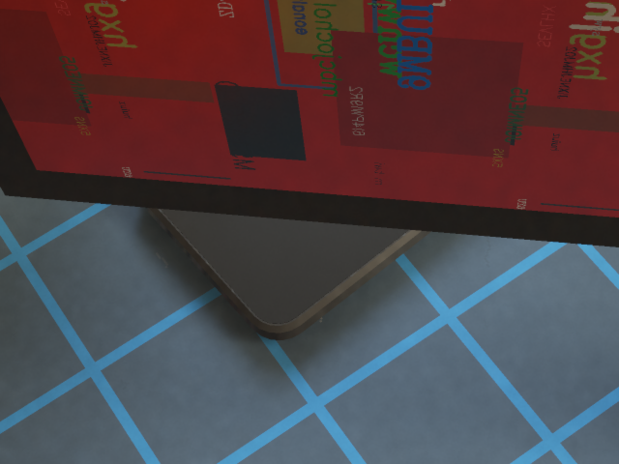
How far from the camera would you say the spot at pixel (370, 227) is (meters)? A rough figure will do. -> about 0.36 meters
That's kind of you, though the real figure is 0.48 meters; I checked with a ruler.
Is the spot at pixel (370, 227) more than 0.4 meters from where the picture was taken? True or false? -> true
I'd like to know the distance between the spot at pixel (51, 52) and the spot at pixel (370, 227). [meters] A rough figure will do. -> about 0.25 meters
